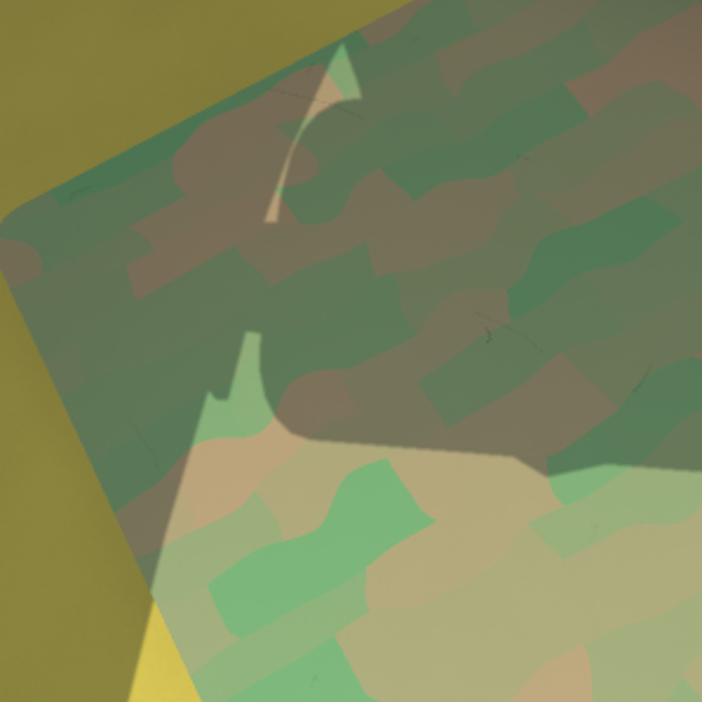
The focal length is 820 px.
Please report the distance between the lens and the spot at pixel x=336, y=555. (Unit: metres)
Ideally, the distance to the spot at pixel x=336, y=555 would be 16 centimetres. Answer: 0.151 metres
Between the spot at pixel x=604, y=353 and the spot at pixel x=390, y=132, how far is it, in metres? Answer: 0.072 metres
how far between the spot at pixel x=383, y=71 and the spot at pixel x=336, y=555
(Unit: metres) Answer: 0.115 metres
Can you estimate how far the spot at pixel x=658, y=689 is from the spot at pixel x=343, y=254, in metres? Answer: 0.108 metres
